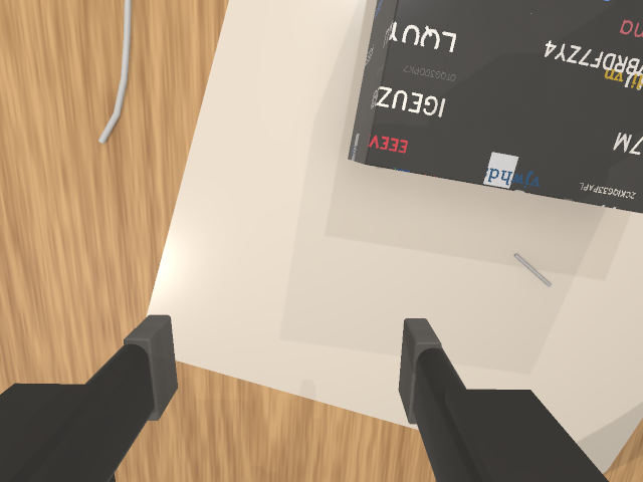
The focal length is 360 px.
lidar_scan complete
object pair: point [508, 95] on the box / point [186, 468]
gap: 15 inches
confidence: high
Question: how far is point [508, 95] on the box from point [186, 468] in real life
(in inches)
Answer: 15 inches

